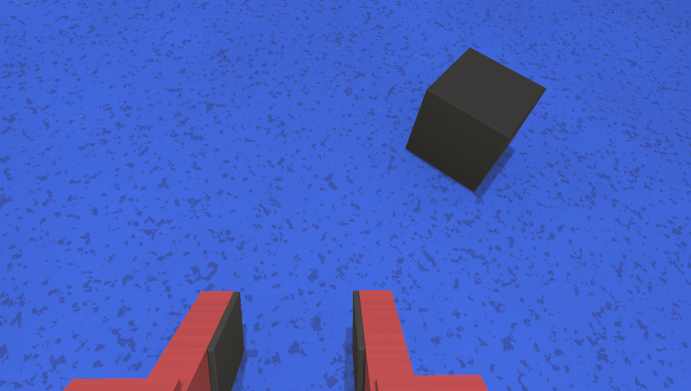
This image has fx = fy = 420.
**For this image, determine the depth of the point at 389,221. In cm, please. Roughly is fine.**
15

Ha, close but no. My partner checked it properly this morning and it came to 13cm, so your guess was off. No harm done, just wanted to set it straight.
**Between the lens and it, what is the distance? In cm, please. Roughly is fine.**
13

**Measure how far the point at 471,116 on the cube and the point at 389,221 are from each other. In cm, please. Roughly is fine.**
4

